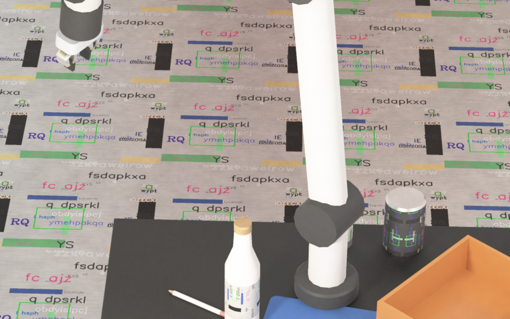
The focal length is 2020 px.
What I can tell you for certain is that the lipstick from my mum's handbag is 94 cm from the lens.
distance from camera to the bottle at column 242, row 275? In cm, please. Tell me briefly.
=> 342 cm, roughly.
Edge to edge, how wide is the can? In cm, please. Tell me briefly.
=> Just about 7 cm.
